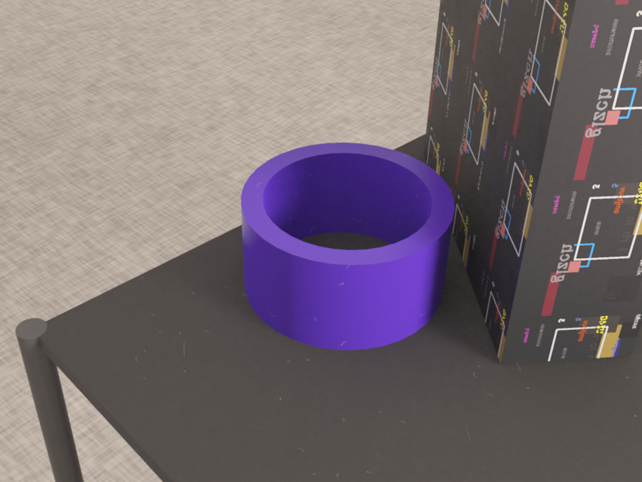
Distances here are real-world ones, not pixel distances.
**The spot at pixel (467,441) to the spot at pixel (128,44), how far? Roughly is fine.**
113 cm

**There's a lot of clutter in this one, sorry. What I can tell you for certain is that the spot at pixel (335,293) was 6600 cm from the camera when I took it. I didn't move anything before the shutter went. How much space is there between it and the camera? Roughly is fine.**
Roughly 36 cm. The 6600 cm figure must have the wrong number or unit.

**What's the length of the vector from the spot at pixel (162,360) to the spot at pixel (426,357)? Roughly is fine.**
11 cm

